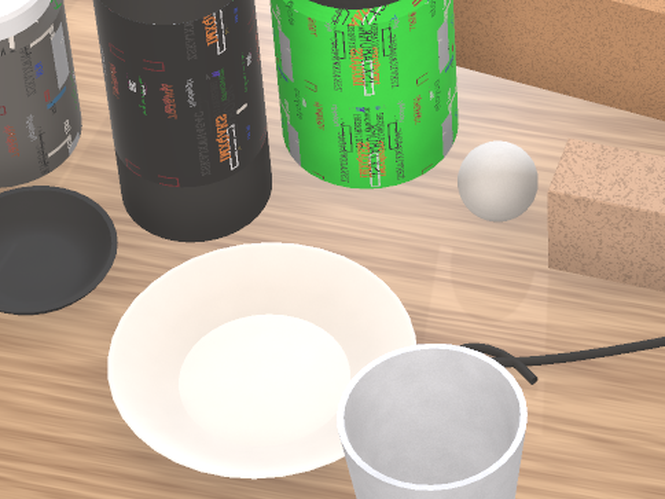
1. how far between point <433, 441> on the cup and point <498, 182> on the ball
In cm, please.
18 centimeters
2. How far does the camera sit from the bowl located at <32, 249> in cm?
181 centimeters
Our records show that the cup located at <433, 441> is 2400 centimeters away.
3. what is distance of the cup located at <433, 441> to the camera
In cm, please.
I think there's been a mix-up: it looks like 166 centimeters, not 2400 centimeters.
